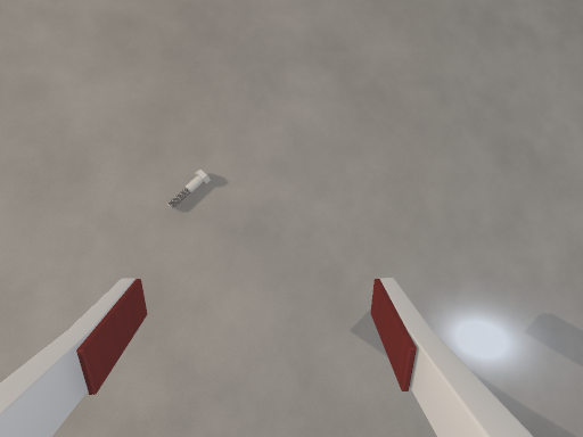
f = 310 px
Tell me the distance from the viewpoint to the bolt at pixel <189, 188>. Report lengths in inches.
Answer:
8.2 inches
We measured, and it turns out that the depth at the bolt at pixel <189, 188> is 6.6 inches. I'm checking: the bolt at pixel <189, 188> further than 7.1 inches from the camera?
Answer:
no
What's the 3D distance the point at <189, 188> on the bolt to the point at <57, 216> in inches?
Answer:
2.6 inches
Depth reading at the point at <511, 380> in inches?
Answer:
7.1 inches
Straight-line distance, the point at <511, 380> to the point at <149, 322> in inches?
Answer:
8 inches
